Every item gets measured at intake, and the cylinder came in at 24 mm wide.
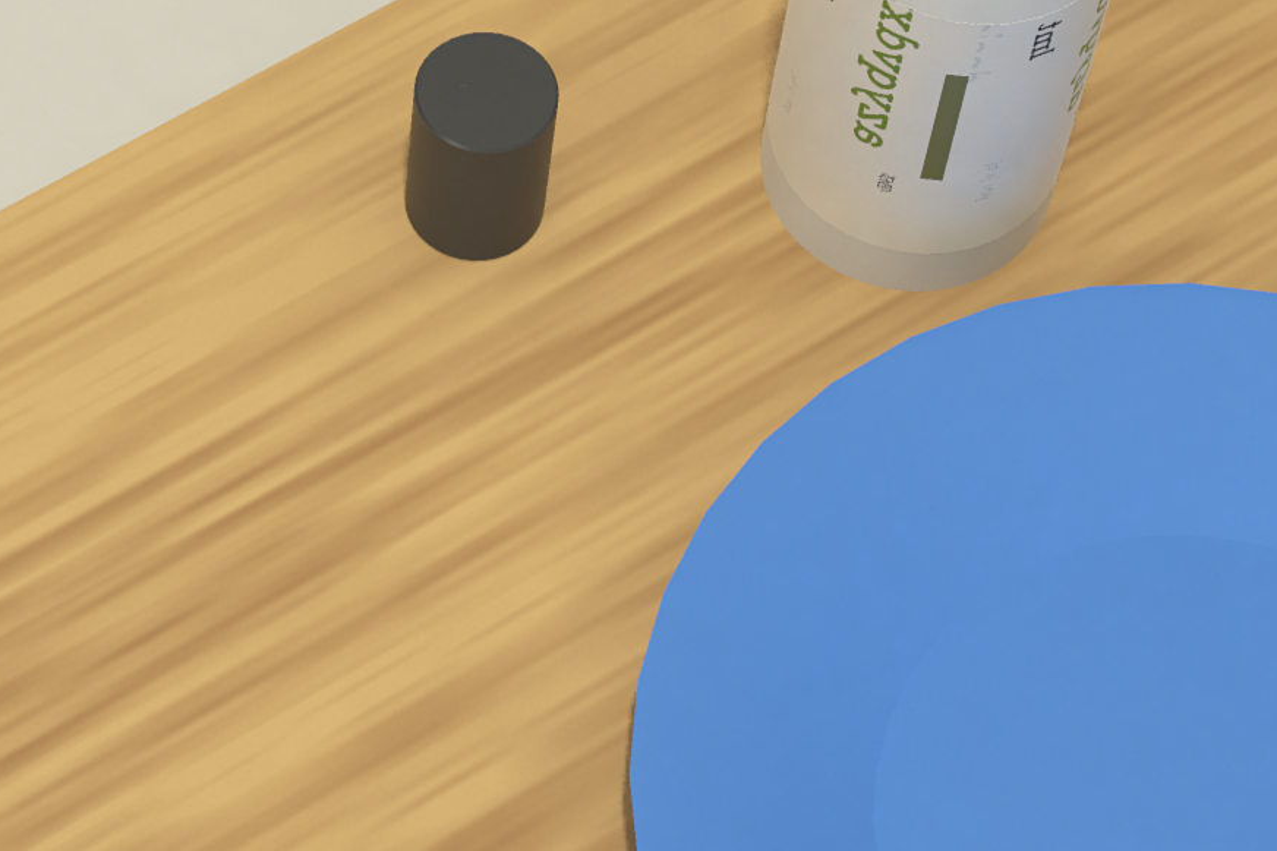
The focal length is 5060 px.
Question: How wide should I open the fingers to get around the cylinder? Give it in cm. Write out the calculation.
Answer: True size = 2.4 cm, as given
Answer: 2.4 cm
